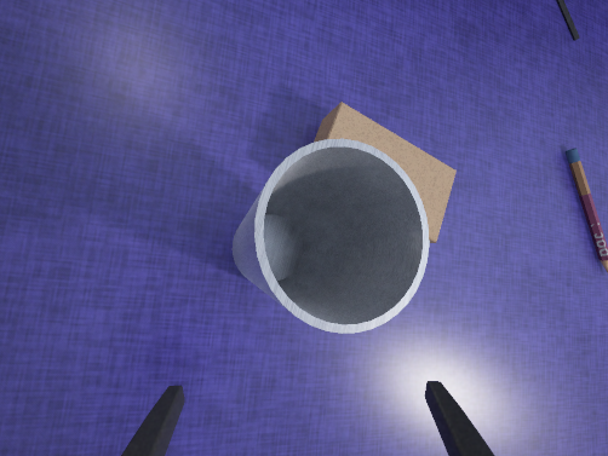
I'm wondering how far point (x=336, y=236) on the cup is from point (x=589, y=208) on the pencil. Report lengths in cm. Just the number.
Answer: 29.5
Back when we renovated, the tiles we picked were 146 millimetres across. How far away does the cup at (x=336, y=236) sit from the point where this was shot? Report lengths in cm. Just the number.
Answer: 19.3
